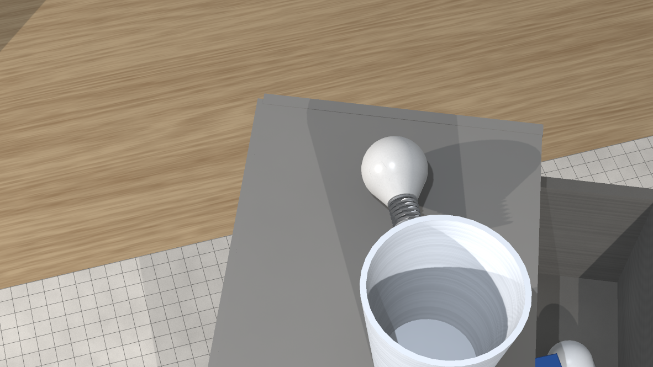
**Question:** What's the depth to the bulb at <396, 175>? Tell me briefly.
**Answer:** 685 mm from the camera.

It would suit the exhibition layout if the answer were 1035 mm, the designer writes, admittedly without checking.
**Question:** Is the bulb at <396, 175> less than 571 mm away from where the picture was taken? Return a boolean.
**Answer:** False

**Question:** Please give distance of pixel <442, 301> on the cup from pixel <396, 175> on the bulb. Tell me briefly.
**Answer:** Straight line: 76 mm.

